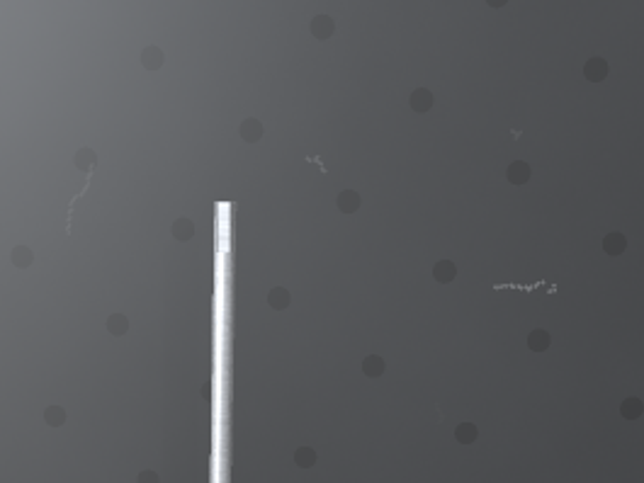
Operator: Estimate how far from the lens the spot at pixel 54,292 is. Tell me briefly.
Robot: Maybe 18.1 cm.
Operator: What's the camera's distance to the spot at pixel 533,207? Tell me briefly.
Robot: Somewhere near 18.2 cm.
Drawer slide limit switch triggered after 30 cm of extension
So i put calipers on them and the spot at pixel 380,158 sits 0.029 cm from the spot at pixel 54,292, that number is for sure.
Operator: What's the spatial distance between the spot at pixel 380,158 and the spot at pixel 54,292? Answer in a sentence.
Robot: About 7.3 cm, going by the photo. Is 0.029 cm a typo?
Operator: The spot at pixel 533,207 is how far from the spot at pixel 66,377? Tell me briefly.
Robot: Around 10.4 cm, point to point.
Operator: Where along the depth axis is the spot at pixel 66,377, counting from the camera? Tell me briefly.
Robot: About 18.1 cm from the camera.
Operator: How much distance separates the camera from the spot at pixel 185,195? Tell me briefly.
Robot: Roughly 18.1 cm.
